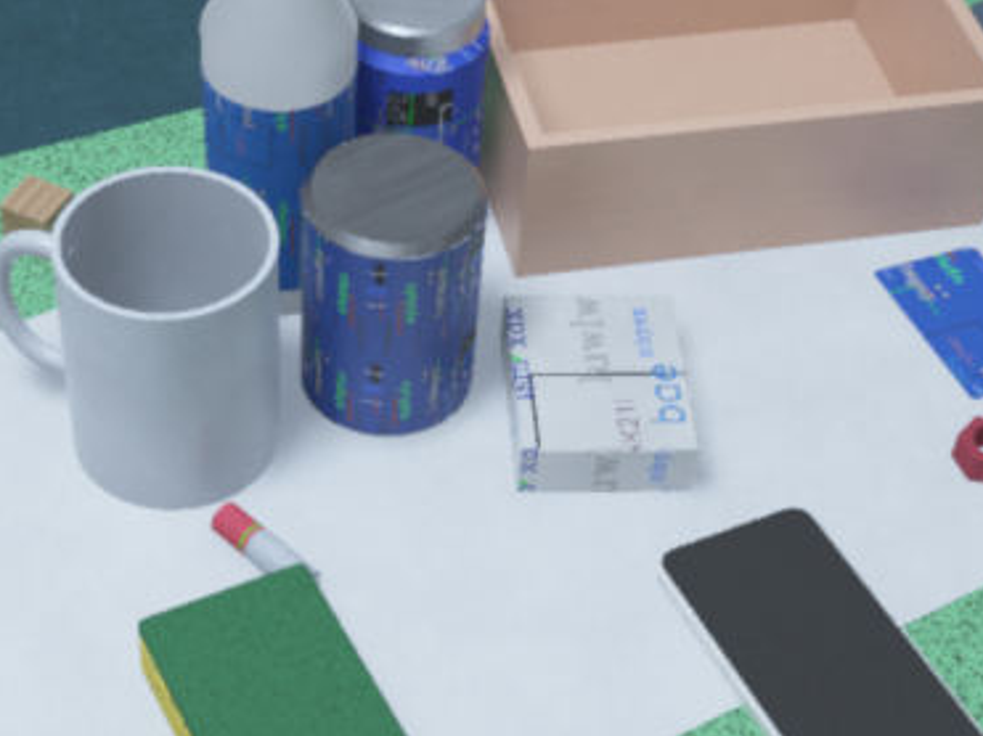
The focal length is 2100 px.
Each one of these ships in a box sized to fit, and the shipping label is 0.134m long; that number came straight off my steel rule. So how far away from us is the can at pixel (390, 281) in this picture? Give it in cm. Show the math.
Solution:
Real size ≈ 12.5 cm
Opposite edges: (393, 133), (393, 435)
Size in the image = 435 - 133 = 302 px
Distance = focal length · real size / size in the image = 2100 · 12.5 / 302 = 86.9 cm
